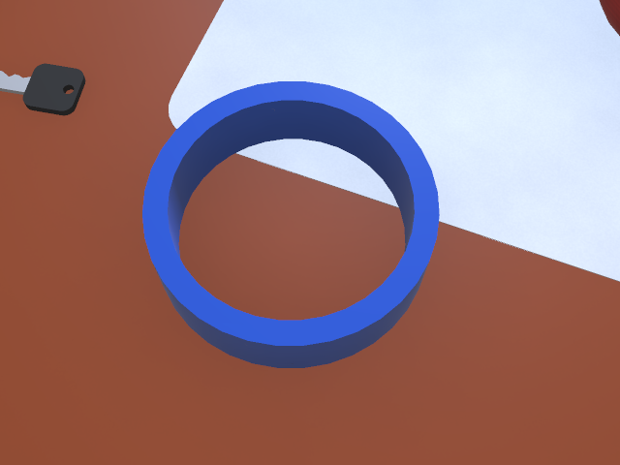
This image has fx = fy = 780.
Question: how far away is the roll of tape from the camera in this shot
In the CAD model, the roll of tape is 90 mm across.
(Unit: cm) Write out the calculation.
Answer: Physical span ~ 9.0 cm, as given
Edge pixels: (150, 173), (424, 271)
Span in pixels = sqrt((424 - 150)**2 + (271 - 173)**2) = 291 px
Distance from the camera = focal length * physical span / span in pixels = 780 * 9.0 / 291 = 24.1 cm
